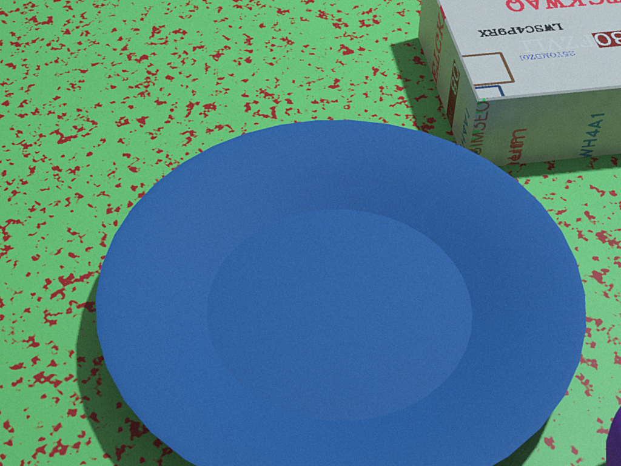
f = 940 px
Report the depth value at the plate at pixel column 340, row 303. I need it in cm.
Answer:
35.1 cm.
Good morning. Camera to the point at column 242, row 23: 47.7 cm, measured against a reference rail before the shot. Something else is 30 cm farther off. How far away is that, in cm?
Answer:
77.7 cm.
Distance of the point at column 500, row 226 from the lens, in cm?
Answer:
36.4 cm.
